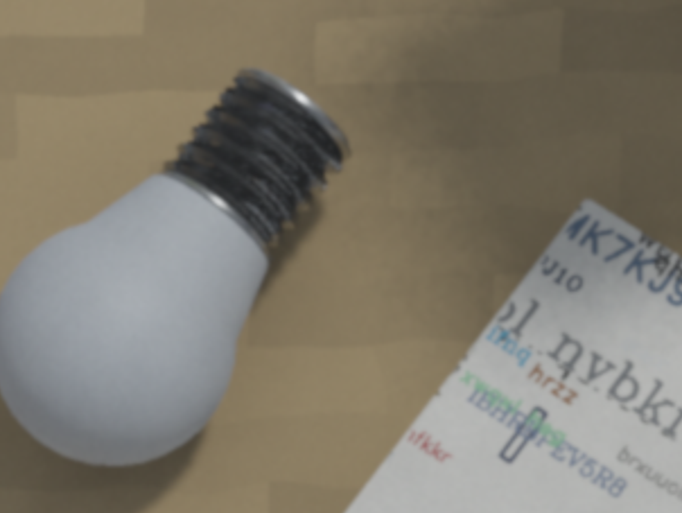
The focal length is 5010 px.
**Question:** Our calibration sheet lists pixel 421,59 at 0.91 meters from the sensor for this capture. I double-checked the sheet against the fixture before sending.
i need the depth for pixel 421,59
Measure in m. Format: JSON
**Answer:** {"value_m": 0.91}

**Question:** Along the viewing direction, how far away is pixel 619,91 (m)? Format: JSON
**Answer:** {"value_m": 0.9}

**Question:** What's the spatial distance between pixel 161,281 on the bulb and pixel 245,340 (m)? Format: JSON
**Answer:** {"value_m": 0.04}

